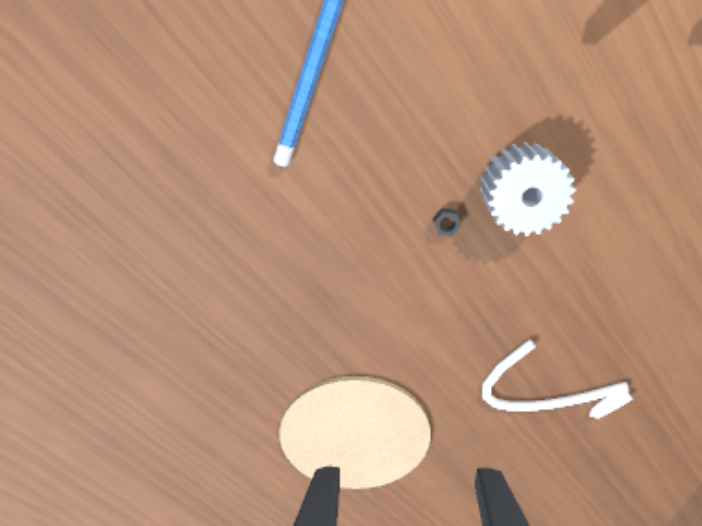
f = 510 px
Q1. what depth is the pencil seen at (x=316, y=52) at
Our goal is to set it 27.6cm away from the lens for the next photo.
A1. approx. 23.1cm

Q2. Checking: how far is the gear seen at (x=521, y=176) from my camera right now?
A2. approx. 23.8cm

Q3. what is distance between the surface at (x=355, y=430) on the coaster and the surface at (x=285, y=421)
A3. approx. 4.7cm

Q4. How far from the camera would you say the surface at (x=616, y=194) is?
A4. approx. 26.4cm

